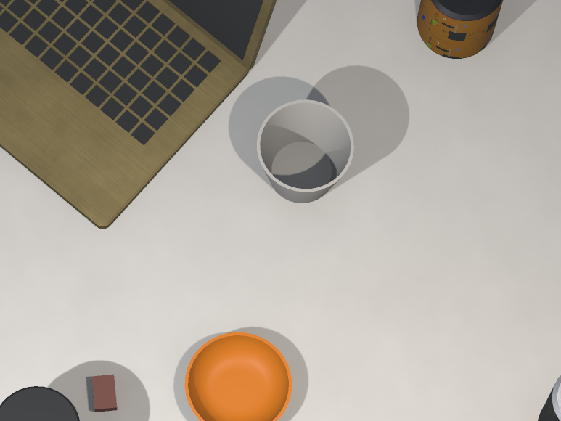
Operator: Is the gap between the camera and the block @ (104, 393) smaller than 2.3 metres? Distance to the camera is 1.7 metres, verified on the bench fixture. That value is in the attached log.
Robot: yes
